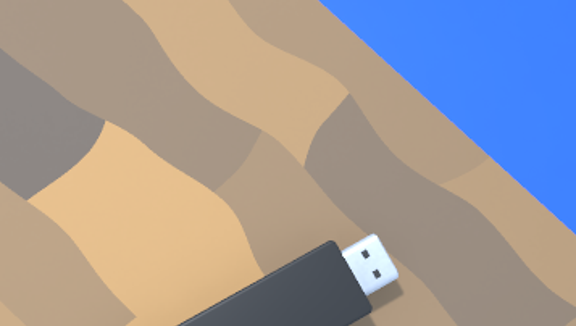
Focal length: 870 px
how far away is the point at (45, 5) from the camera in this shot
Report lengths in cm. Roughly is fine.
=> 15 centimetres
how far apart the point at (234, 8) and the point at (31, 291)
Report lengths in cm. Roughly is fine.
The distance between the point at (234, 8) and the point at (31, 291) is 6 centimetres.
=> 6 centimetres
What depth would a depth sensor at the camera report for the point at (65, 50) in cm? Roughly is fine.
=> 15 centimetres
